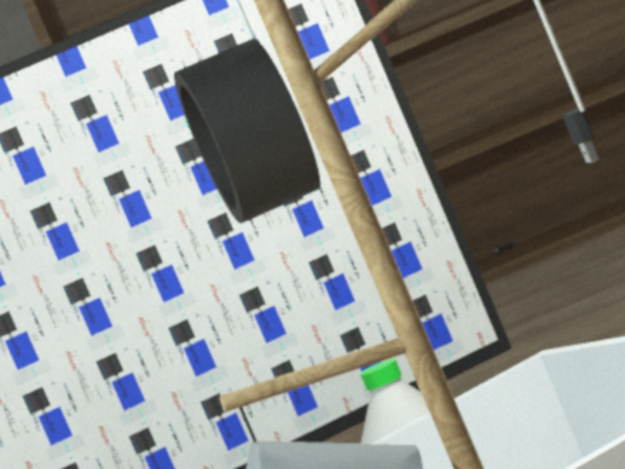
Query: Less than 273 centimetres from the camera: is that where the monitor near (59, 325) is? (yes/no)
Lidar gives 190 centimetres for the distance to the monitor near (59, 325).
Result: yes
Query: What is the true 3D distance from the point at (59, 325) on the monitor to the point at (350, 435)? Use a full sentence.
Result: The 3D distance between the point at (59, 325) on the monitor and the point at (350, 435) comes to 68 centimetres.
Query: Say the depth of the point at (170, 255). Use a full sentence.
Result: The range from the camera to the point at (170, 255) is 193 centimetres.
